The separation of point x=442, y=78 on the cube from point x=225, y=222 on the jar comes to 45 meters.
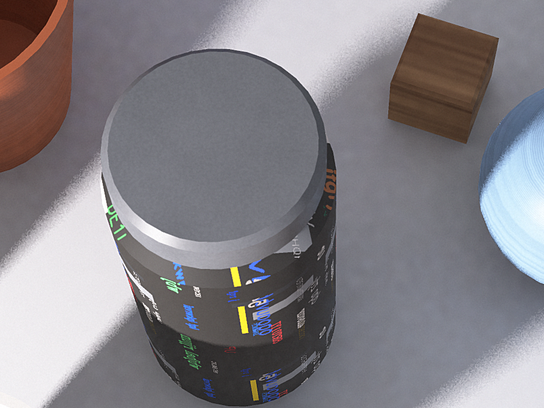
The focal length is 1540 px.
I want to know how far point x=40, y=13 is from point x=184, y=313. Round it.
0.16 meters
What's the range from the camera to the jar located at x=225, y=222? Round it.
0.37 meters
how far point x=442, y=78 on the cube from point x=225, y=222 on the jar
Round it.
It looks closer to 0.15 meters, so I'd double-check that 45 meters.
